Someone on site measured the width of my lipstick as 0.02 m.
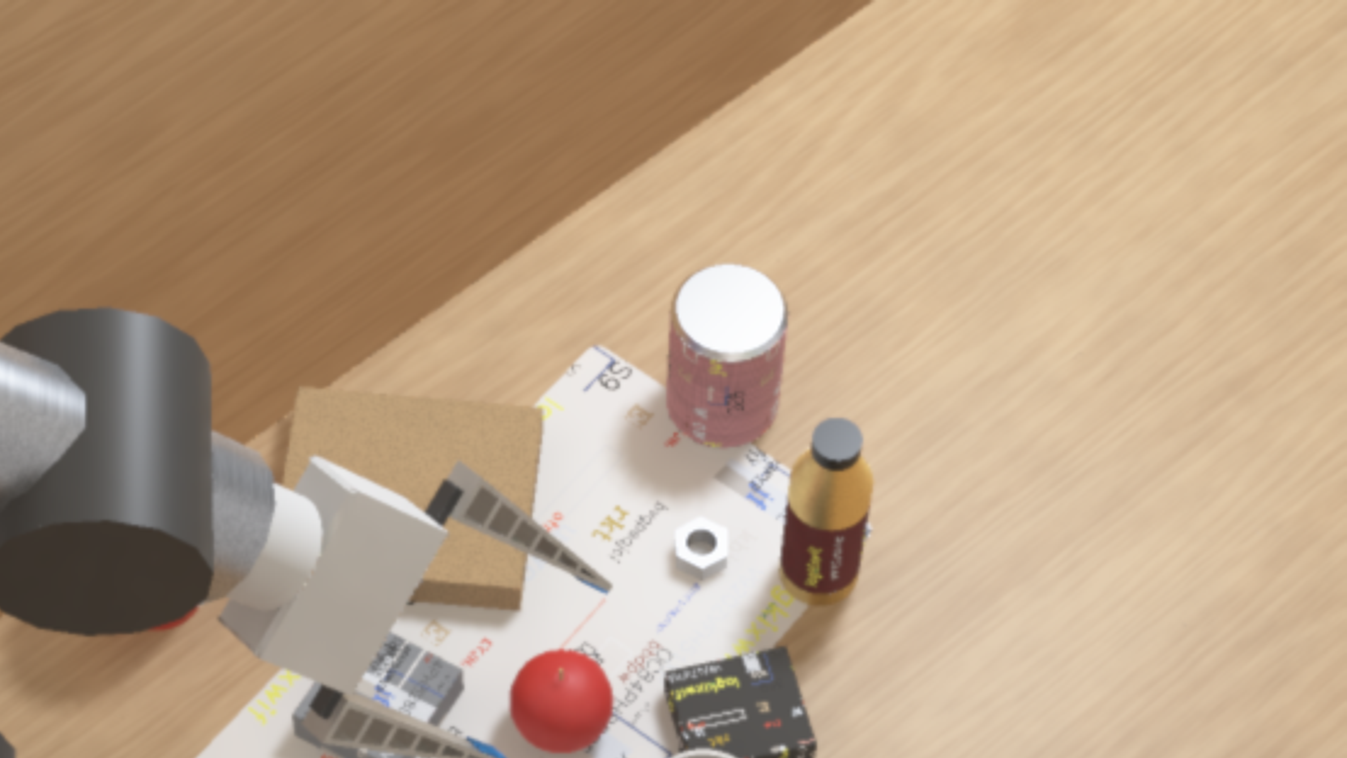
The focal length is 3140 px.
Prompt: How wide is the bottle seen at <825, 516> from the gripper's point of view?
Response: 0.05 m.

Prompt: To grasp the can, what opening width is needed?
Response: 0.07 m.

